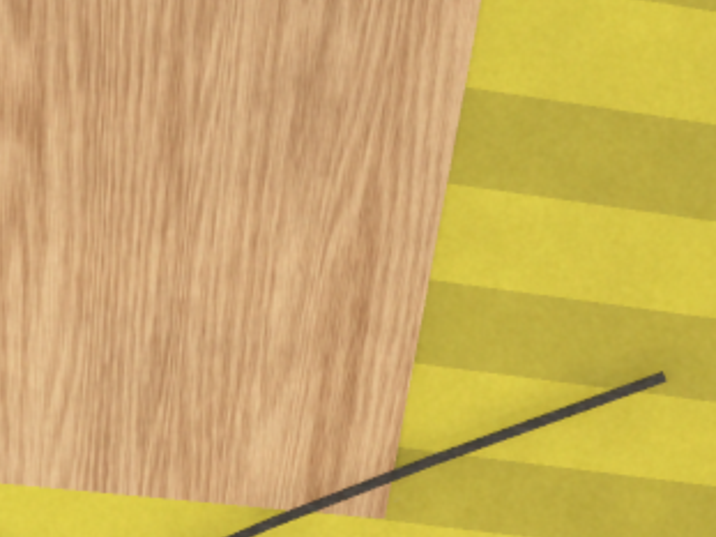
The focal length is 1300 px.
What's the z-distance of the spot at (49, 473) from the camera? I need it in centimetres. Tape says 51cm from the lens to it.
The camera is 51cm from the spot at (49, 473).

